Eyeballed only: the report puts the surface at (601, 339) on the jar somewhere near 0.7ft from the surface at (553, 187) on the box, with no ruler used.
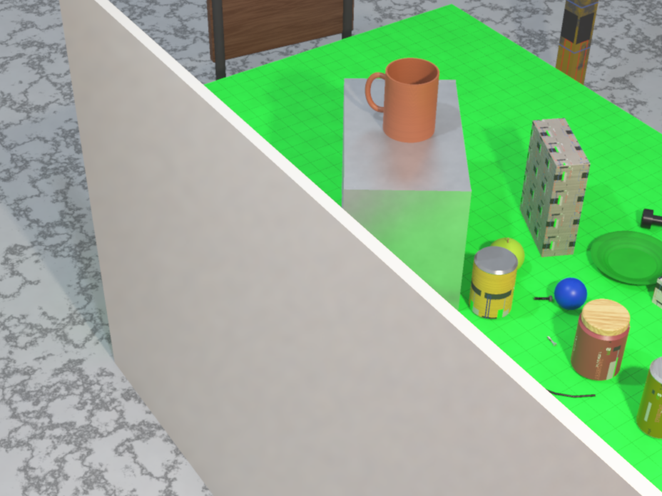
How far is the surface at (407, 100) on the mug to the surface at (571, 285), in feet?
1.4ft.

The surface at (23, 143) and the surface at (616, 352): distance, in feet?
7.9ft.

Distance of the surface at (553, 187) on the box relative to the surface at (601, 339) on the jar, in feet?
1.1ft.

